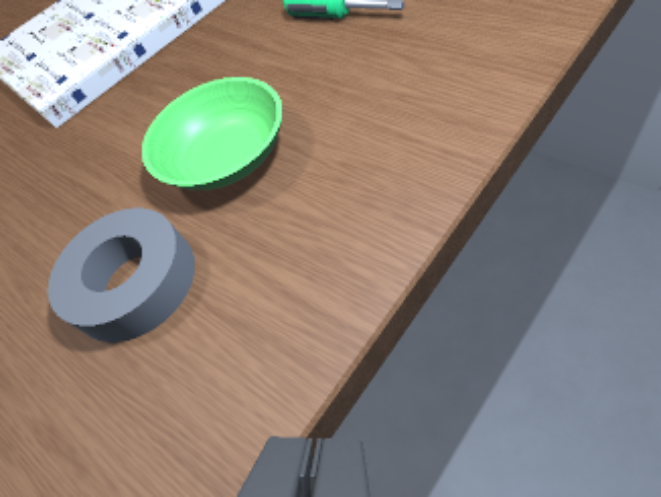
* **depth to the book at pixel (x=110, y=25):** 15.8 inches
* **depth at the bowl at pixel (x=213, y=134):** 12.4 inches
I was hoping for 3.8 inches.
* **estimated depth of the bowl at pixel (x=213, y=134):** 12.4 inches
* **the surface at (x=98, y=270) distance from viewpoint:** 10.7 inches
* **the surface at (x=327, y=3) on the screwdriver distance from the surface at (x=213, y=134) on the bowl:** 4.6 inches
